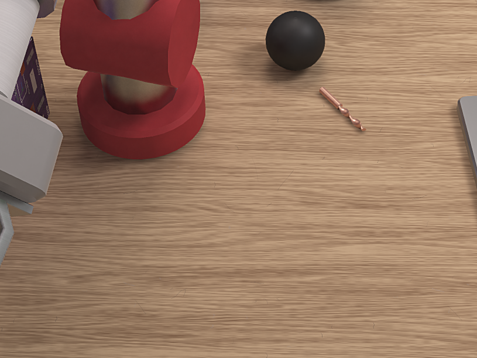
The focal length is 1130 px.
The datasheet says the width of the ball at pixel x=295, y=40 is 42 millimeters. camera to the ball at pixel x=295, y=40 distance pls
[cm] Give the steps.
Real size: about 4.2 cm (your figure)
Edges: (266, 40), (325, 40)
Size in the image = 325 - 266 = 59 px
Distance from the camera = focal length * real size / size in the image = 1130 * 4.2 / 59 = 80.4 cm
